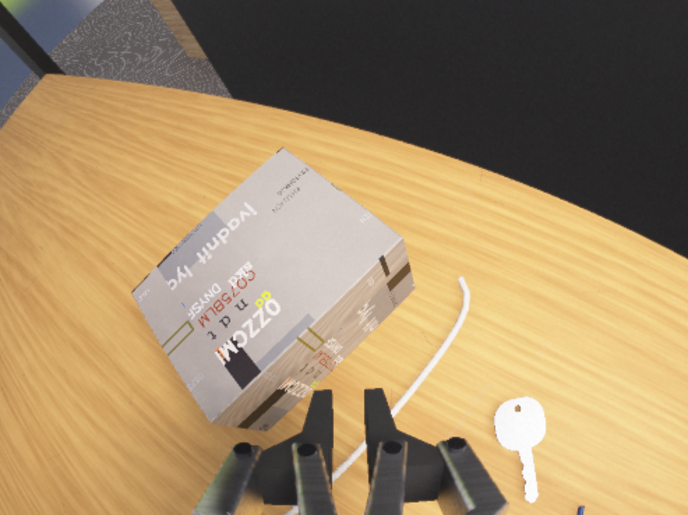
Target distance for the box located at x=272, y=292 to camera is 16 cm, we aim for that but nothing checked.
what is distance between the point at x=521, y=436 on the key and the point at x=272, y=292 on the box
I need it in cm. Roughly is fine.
Approx. 14 cm.
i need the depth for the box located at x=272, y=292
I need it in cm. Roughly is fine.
Approx. 18 cm.
